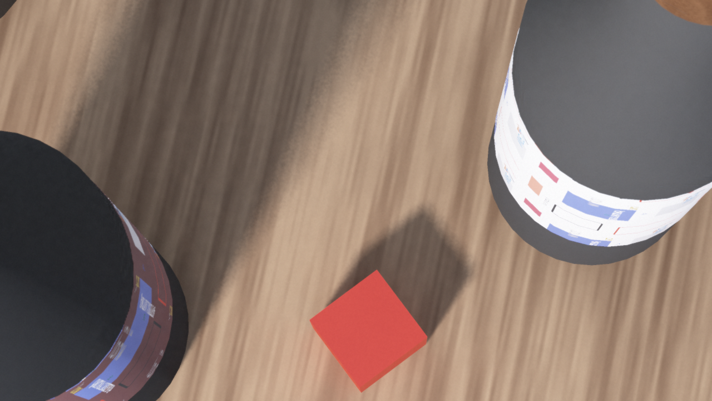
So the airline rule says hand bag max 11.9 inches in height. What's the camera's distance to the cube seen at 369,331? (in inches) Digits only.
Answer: 20.1
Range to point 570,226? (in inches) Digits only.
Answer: 18.8
